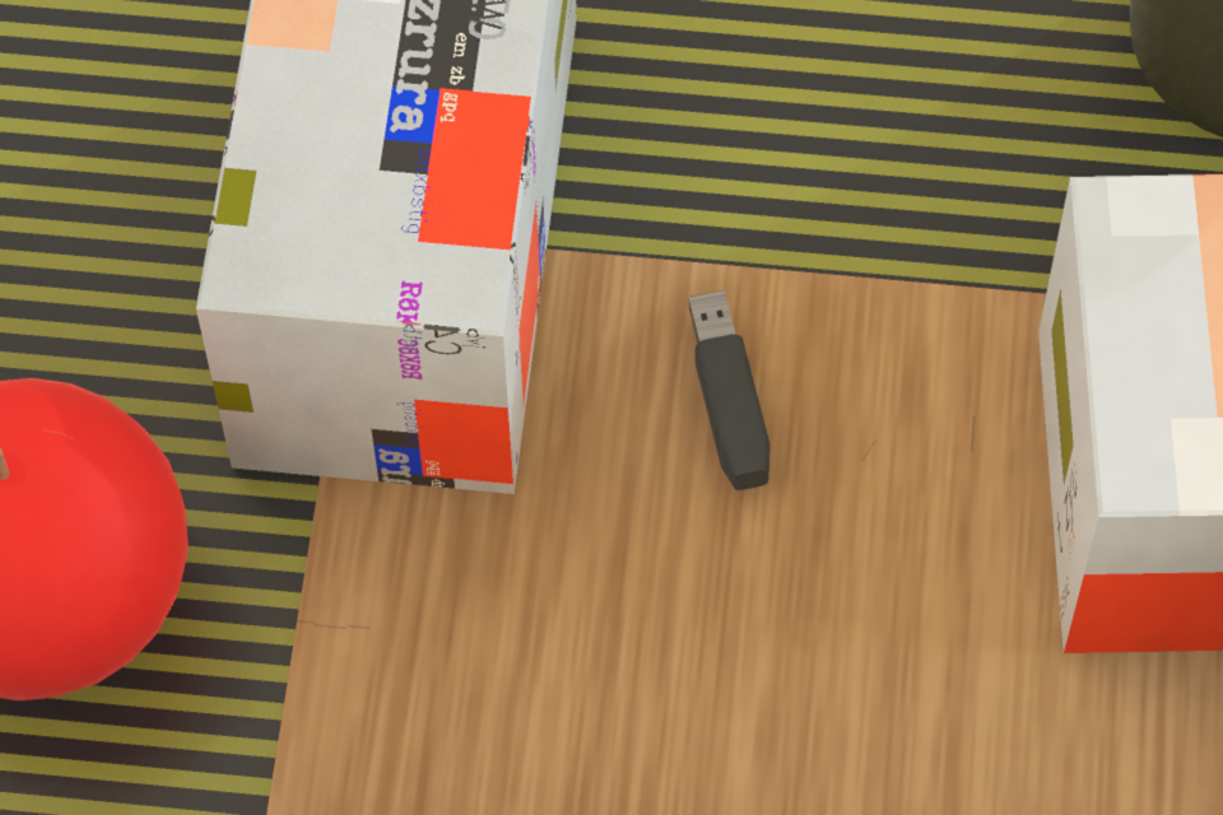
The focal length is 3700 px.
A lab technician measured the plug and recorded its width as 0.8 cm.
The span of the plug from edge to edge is 0.8 cm.
